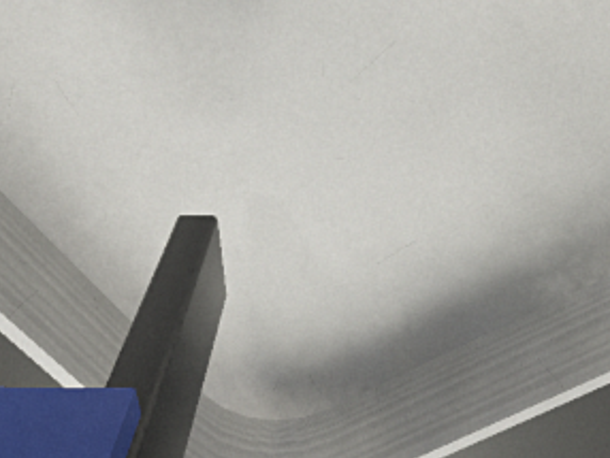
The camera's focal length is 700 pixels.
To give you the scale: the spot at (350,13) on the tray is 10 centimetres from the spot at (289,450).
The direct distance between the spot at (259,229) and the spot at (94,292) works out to 3.7 centimetres.
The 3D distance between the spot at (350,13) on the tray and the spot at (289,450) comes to 10 centimetres.
